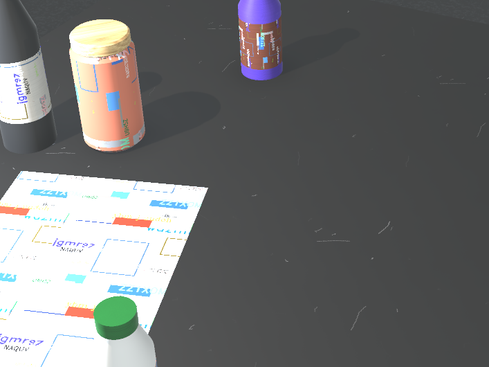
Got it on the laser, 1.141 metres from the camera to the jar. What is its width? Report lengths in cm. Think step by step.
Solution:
Depth ~ 114.1 cm (from the question)
Edge pixels: (76, 90), (138, 80)
Size in the image = sqrt((138 - 76)**2 + (90 - 80)**2) = 63 px
Focal length ~ 930 px
True size = depth * size in the image / focal length = 114.1 * 63 / 930 = 7.7 cm
